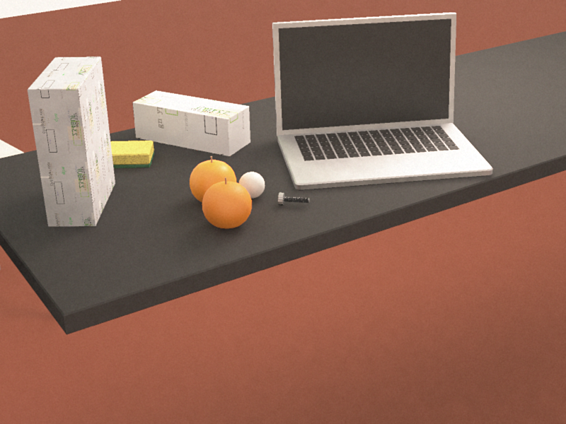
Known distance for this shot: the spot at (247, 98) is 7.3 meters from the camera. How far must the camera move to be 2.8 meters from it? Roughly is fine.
4.5 meters

